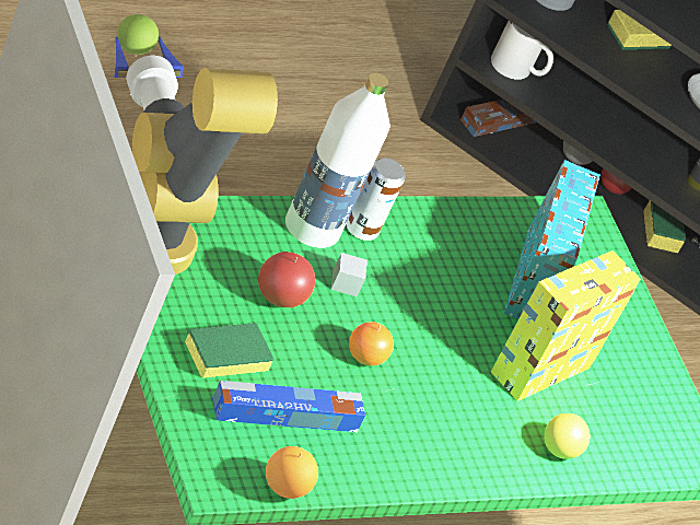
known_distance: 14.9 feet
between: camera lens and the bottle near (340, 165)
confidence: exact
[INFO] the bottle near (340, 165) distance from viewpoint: 14.9 feet
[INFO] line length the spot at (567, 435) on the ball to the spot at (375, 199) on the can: 1.7 feet
